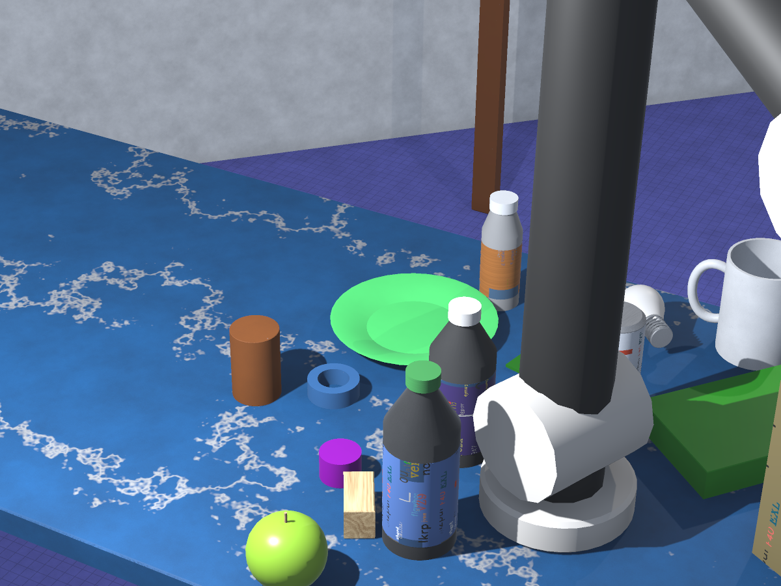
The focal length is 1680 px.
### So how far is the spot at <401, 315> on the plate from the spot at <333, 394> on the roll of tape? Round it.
Around 18 cm

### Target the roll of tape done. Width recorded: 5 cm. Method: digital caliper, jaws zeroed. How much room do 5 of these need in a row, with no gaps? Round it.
25 cm

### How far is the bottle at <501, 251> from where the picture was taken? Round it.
Around 172 cm

